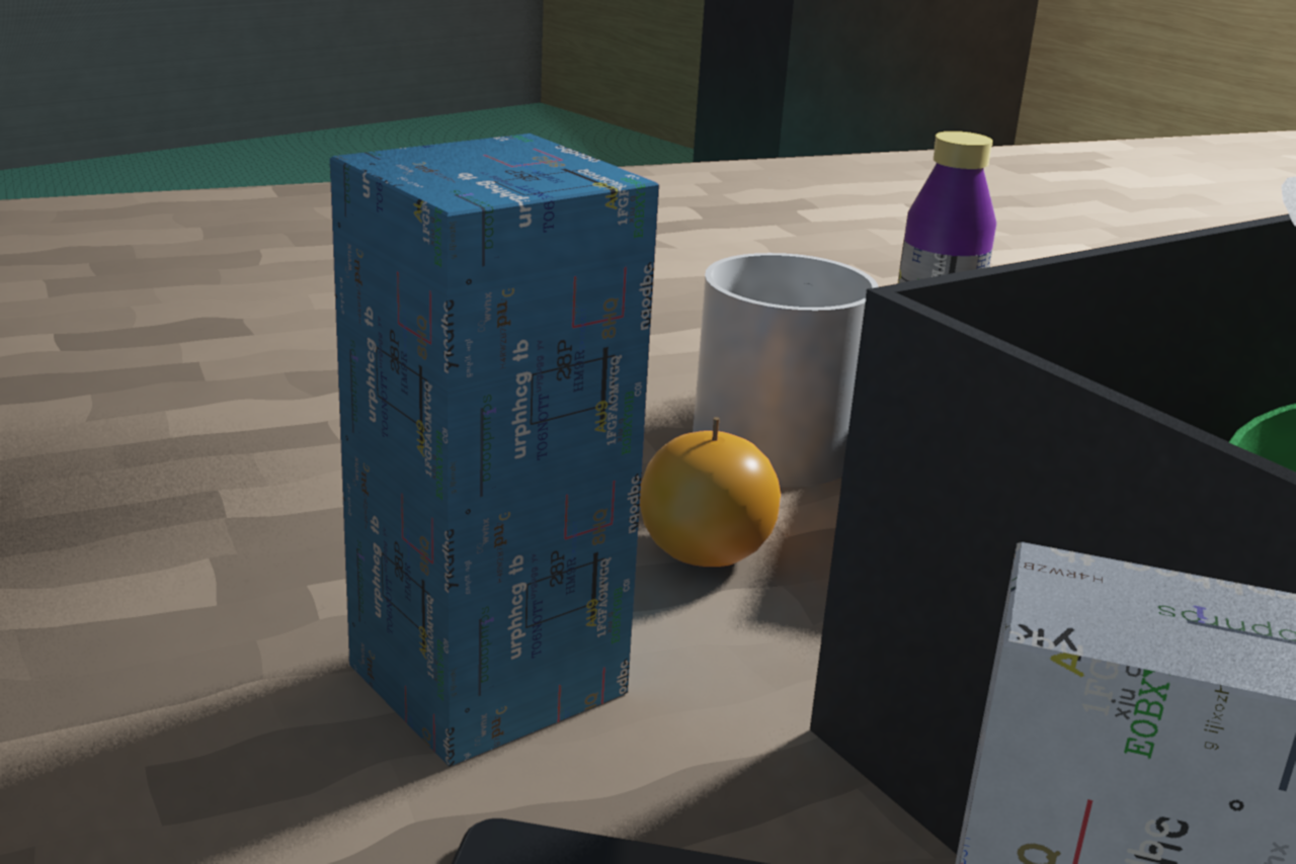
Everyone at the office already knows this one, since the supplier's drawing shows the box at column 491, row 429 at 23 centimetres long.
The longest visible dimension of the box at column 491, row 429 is 23 centimetres.
